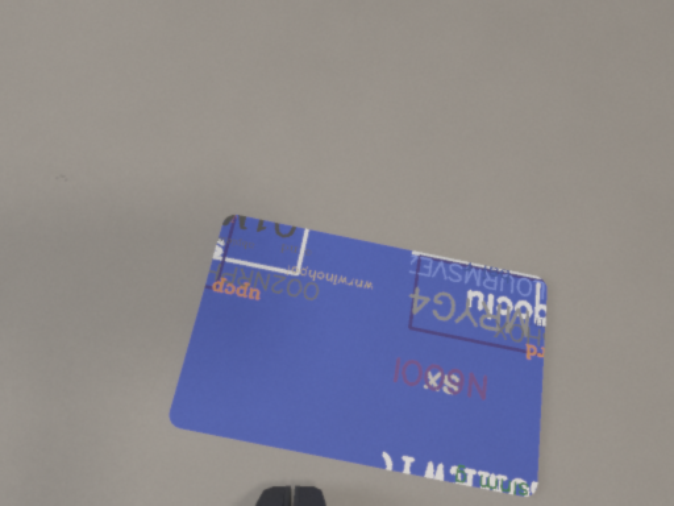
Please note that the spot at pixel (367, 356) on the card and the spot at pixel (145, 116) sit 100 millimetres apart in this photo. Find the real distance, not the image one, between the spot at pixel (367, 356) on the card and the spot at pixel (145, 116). 100 millimetres
